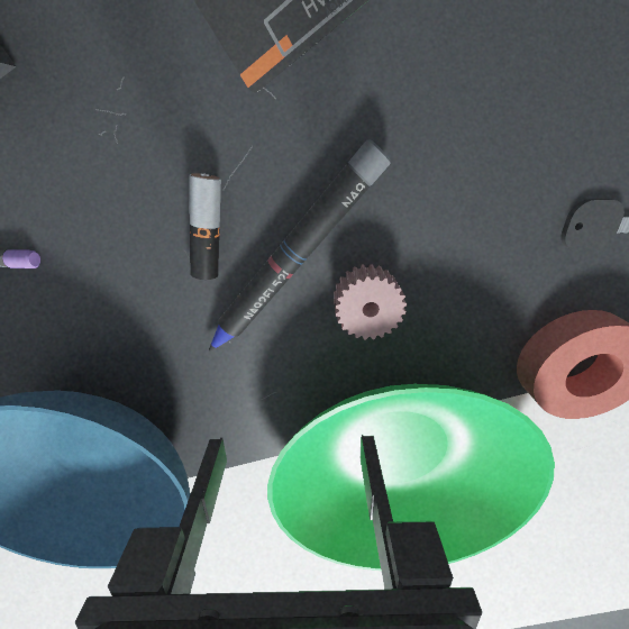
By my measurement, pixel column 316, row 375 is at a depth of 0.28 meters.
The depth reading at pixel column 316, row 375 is 0.28 meters.
